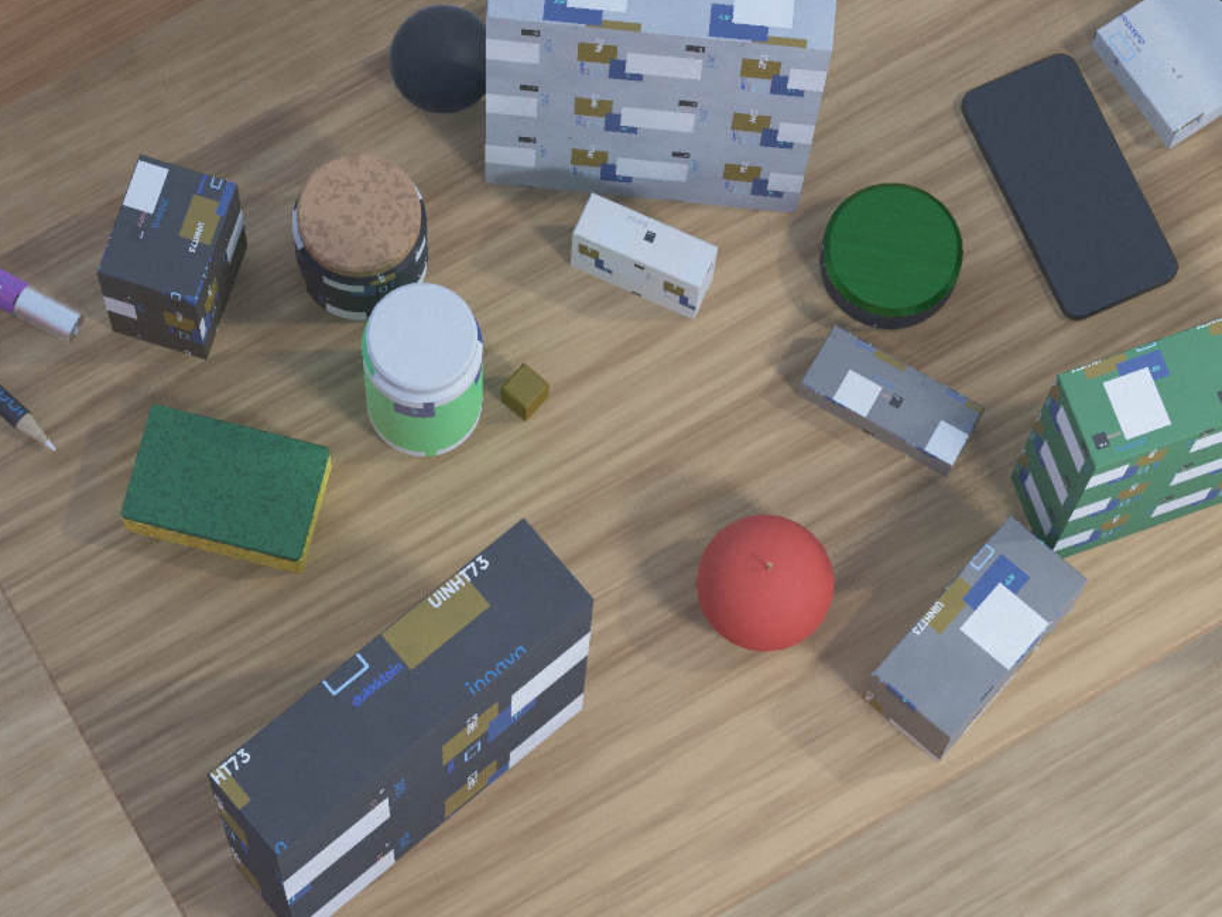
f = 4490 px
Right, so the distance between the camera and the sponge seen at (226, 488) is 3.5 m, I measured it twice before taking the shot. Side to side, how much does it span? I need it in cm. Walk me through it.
Distance ≈ 350.0 cm (your figure)
Opposite edges: (210, 551), (242, 425)
Size in the image = √((242 − 210)² + (551 − 425)²) = 130 px
Physical size = distance × size in the image / focal length = 350.0 × 130 / 4490 = 10.1 cm
